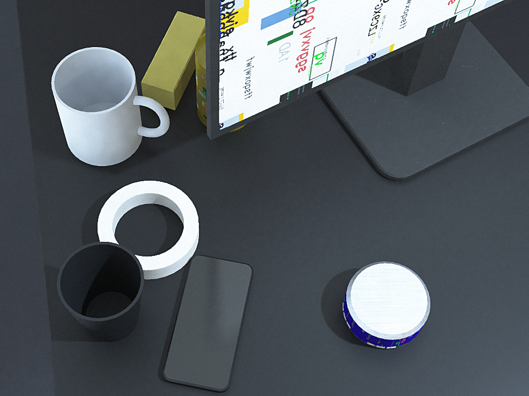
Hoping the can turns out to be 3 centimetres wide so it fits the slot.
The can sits 85 centimetres from the camera.
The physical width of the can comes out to 8 centimetres.
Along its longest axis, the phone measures 14 centimetres.
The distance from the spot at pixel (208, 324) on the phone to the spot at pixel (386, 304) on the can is 18 centimetres.
